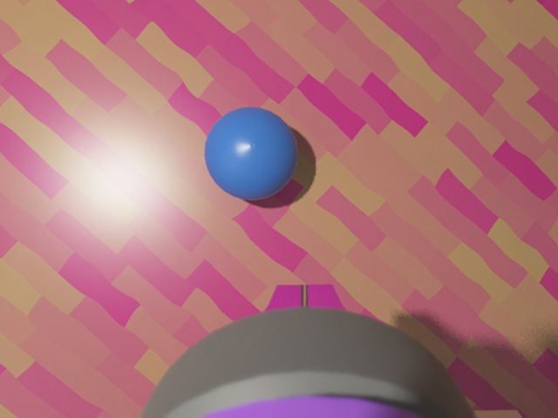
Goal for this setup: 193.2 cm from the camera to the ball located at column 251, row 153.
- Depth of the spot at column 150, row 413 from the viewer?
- approx. 7.2 cm
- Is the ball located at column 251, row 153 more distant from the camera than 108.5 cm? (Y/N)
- N
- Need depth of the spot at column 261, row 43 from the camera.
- approx. 37.1 cm
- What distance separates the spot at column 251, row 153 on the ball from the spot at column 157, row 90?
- approx. 11.4 cm
